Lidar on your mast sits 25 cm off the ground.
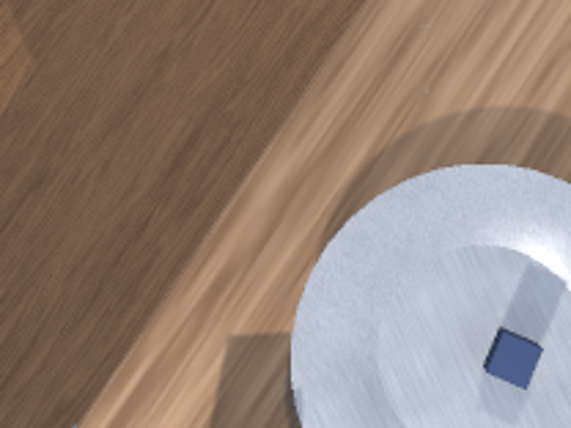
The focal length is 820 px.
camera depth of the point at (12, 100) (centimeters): 127
